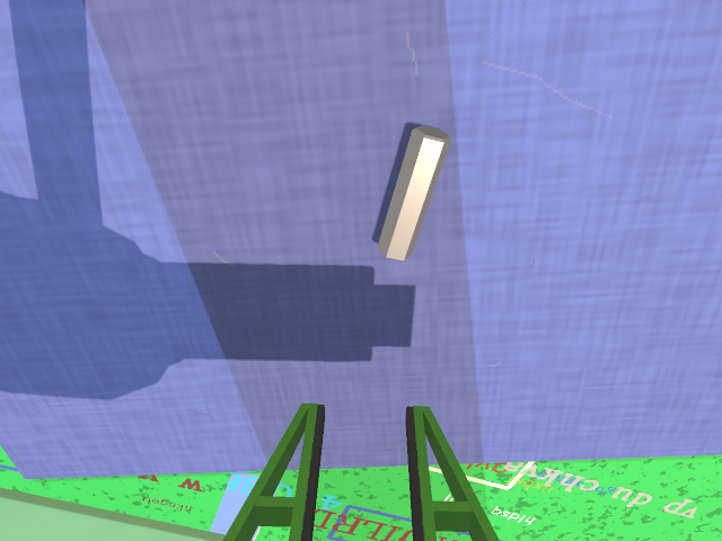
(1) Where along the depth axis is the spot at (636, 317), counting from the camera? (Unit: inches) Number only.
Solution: 6
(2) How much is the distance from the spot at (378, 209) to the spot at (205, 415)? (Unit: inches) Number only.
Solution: 4
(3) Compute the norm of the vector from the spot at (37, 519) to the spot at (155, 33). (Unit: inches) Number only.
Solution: 17.6
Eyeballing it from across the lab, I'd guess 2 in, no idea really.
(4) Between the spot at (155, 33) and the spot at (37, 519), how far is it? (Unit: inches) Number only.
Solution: 17.6
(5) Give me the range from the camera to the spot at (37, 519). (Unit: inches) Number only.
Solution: 16.1
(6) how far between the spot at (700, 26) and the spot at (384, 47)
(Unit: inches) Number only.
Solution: 2.7
